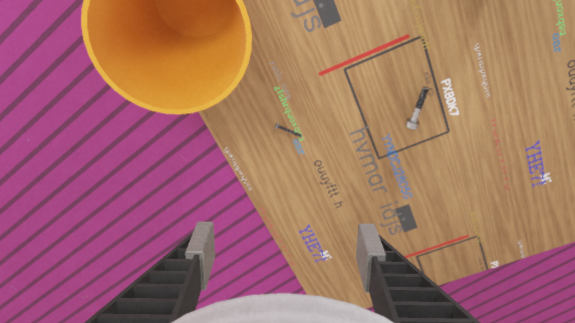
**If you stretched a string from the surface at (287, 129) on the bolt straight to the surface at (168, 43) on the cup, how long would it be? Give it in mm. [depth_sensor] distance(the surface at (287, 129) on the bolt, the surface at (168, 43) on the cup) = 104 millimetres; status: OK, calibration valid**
104 millimeters

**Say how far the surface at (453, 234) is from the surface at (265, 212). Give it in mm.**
164 millimeters

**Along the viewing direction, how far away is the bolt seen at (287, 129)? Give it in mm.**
334 millimeters

